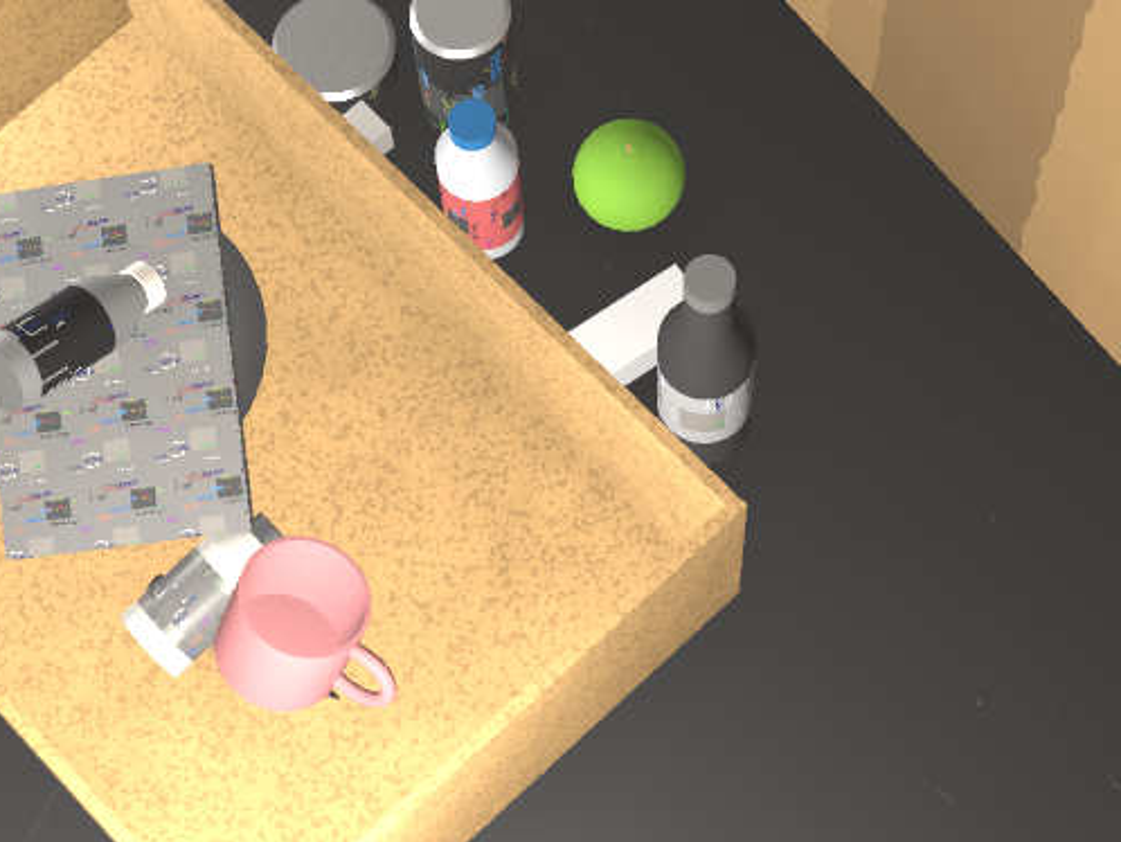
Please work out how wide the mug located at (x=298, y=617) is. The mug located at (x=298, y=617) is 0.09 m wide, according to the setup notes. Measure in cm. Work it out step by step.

Real size = 9.0 cm (your figure)
No estimate is needed, so the answer is 9.0 cm.
